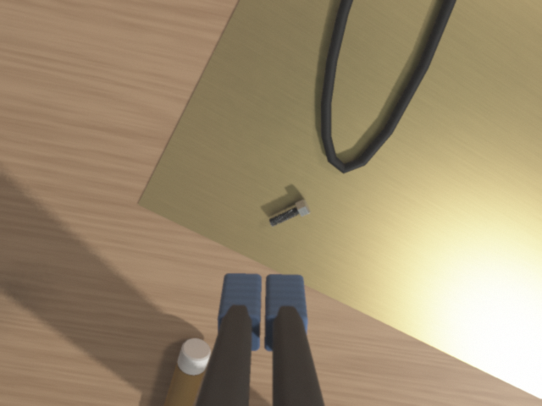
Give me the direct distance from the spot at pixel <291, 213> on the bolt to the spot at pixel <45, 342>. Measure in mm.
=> Roughly 183 mm.
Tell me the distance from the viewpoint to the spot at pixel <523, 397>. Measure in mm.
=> Roughly 311 mm.
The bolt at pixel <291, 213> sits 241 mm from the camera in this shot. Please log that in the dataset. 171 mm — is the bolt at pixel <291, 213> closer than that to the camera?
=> No.
